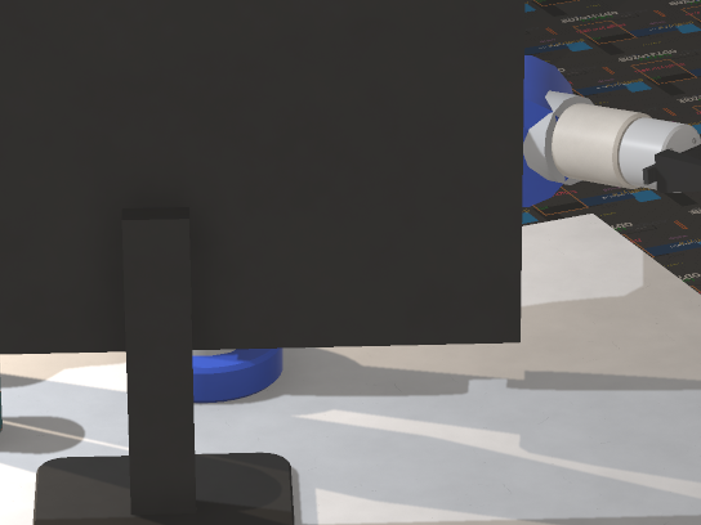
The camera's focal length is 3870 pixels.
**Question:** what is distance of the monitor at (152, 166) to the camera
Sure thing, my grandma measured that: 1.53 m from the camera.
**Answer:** 1.53 m from the camera.

